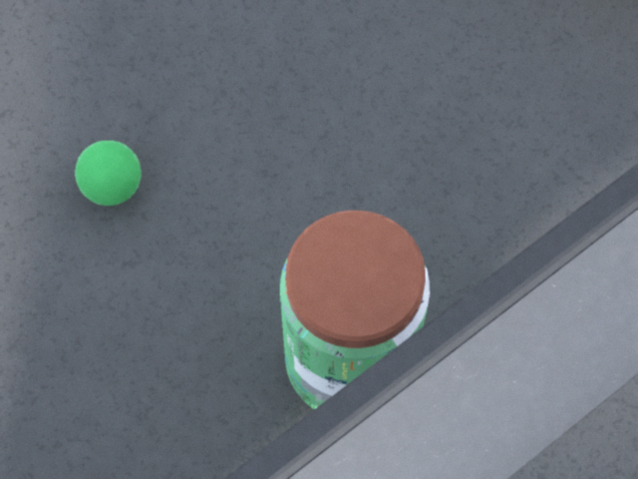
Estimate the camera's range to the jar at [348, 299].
734 millimetres.
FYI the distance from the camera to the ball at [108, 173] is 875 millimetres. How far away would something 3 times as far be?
2625 millimetres.
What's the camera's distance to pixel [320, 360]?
760 millimetres.
